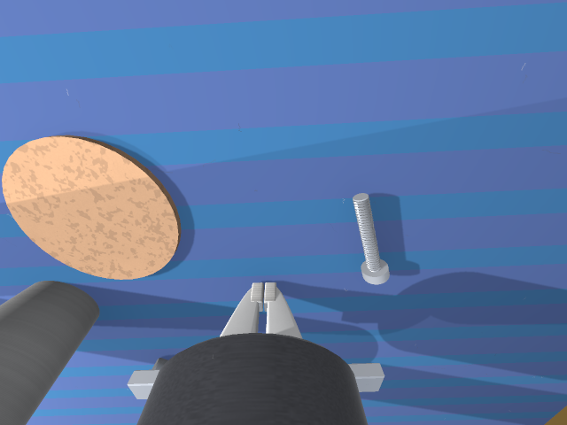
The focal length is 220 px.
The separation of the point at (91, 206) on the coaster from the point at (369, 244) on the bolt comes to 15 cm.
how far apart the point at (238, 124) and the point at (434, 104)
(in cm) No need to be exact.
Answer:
9 cm
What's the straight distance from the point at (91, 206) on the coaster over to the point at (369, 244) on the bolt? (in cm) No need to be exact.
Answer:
15 cm
